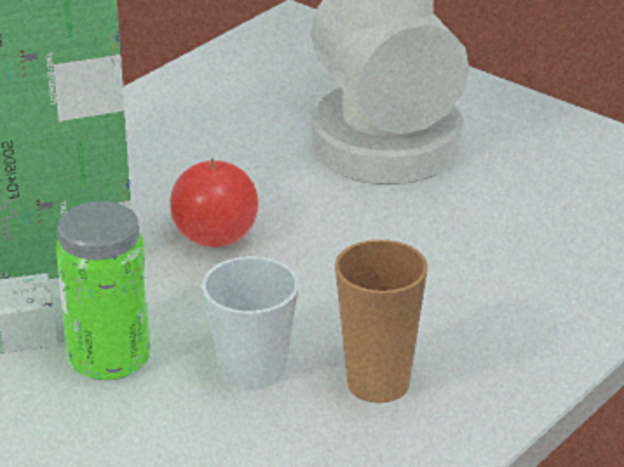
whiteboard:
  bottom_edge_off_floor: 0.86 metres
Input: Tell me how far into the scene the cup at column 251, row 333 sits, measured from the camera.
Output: ~1.23 metres.
